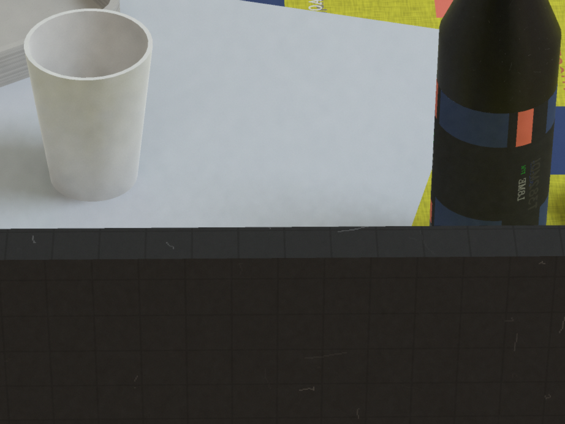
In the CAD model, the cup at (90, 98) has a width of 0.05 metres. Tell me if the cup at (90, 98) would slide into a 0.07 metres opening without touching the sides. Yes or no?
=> Yes.
